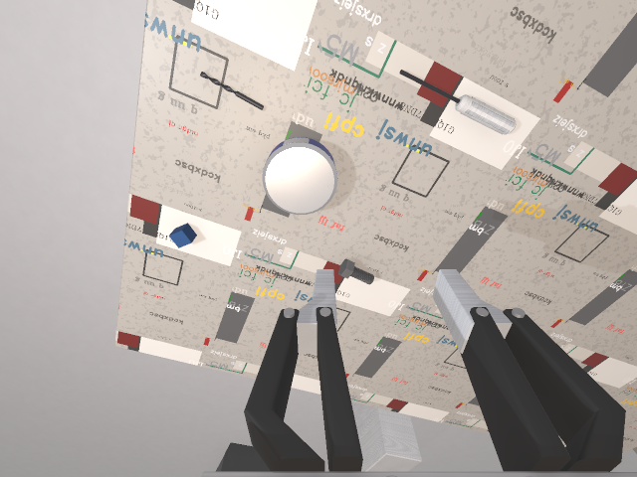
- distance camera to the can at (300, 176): 320mm
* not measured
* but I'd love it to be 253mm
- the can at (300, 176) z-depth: 320mm
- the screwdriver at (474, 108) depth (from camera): 303mm
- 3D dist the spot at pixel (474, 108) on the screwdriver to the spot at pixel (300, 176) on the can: 196mm
